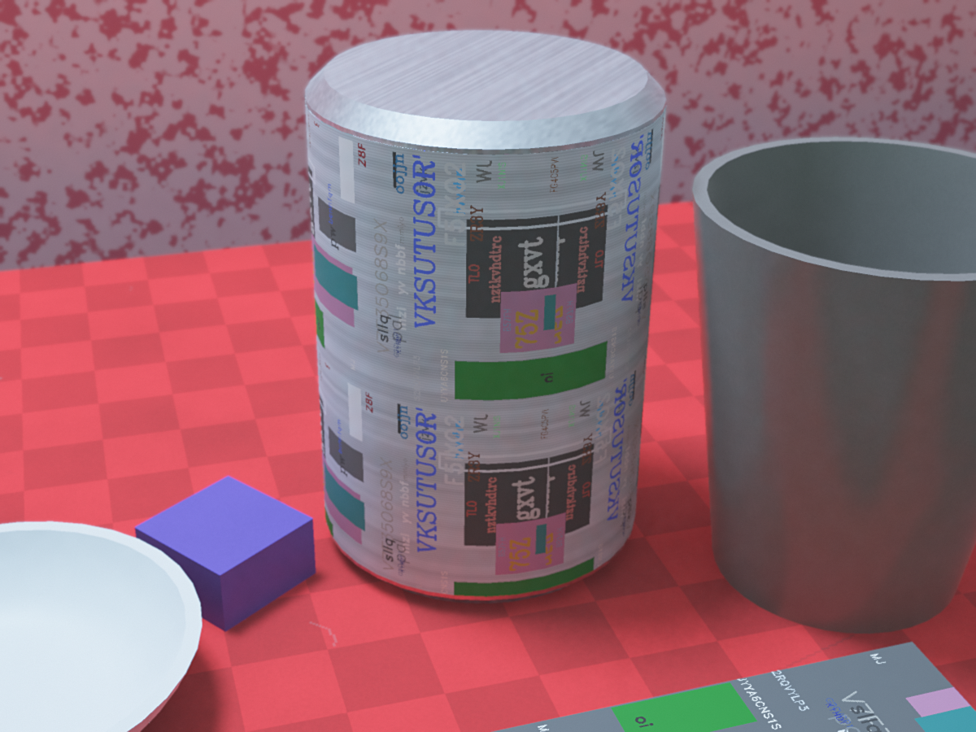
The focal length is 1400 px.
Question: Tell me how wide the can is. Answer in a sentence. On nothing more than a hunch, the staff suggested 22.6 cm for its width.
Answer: That'd be about 7.1 cm.

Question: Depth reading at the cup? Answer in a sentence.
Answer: The cup sits about 26.4 cm away.

